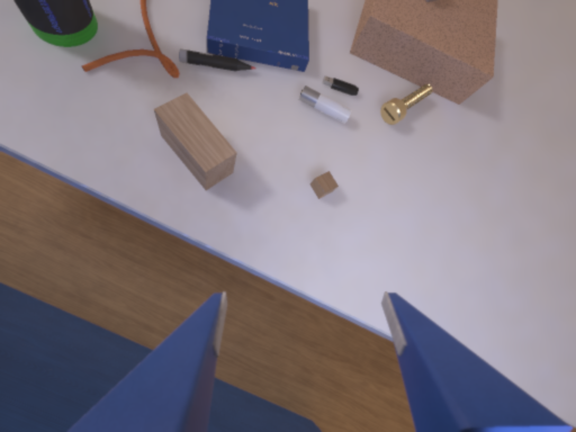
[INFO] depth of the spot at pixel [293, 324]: 101 centimetres
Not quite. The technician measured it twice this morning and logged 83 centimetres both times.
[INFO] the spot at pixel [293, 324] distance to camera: 83 centimetres
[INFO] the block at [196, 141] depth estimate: 22 centimetres
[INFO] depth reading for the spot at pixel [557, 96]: 42 centimetres
